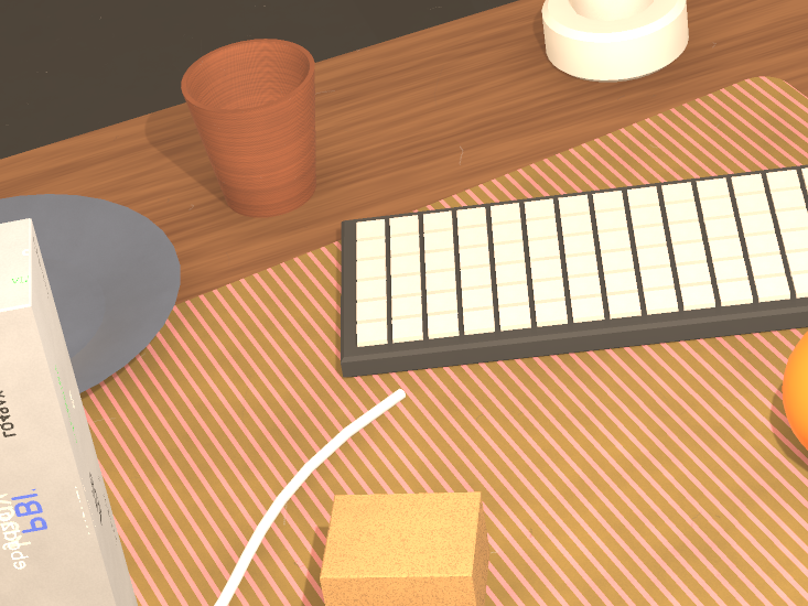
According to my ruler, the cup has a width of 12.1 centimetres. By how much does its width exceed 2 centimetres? 10.1 centimetres
